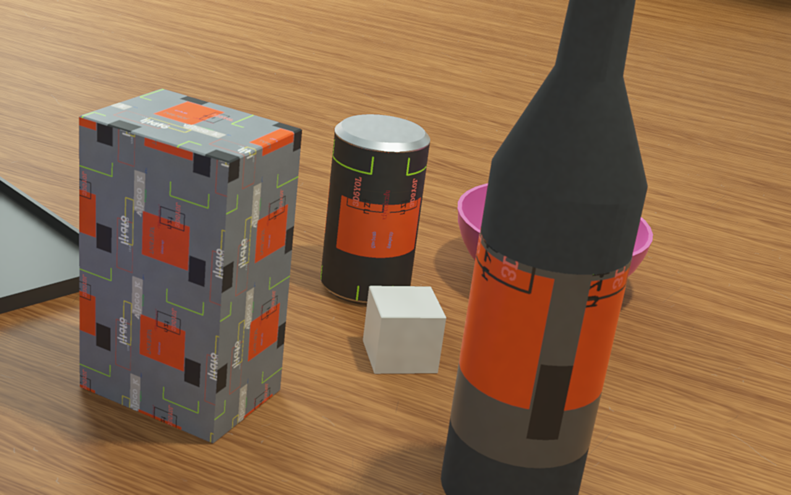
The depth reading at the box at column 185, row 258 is 0.59 metres.
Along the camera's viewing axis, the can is 0.76 metres out.
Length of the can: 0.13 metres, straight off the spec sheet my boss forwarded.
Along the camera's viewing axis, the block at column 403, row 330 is 0.69 metres out.
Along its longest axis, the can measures 0.13 metres.
